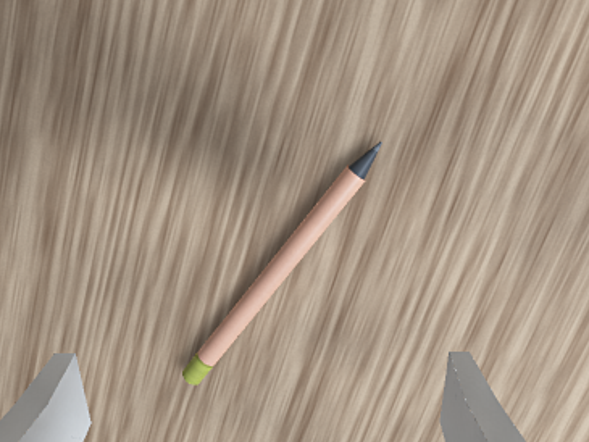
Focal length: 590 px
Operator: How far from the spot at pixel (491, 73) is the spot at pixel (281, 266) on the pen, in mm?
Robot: 100
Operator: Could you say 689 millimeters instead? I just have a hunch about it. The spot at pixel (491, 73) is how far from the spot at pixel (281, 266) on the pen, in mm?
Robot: 100
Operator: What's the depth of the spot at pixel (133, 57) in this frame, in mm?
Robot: 206
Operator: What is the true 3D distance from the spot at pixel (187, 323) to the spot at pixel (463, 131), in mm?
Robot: 128
